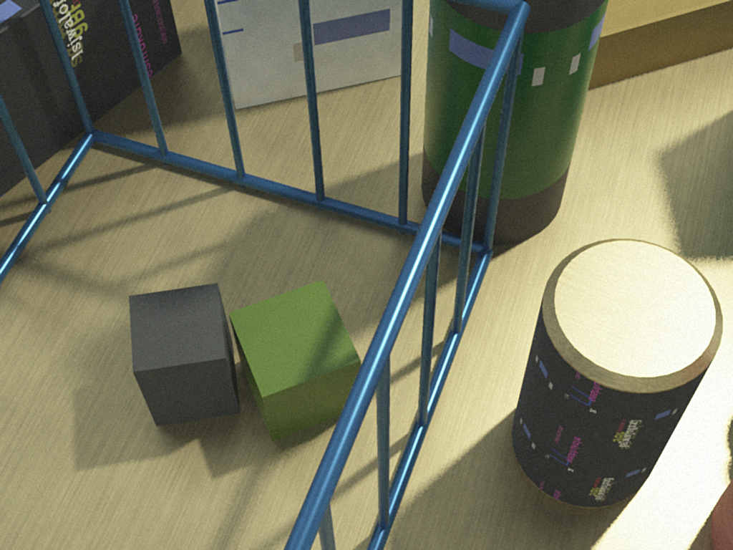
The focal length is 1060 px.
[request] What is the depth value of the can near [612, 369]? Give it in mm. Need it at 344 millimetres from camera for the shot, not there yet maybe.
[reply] 372 millimetres
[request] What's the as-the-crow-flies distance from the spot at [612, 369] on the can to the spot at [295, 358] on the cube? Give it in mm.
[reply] 148 millimetres
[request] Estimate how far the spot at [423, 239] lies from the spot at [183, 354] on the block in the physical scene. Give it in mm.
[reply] 156 millimetres
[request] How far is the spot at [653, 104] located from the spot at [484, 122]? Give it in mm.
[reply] 262 millimetres
